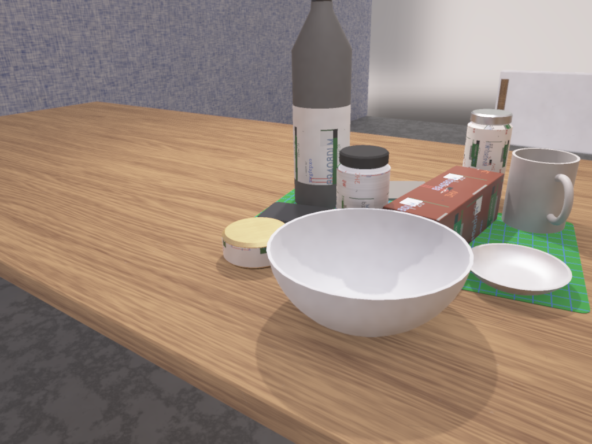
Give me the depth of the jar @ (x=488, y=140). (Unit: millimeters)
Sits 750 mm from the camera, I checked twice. 750
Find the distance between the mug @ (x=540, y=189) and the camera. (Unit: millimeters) 667
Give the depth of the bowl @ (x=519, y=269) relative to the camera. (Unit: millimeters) 584
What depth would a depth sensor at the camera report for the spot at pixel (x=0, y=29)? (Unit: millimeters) 2446
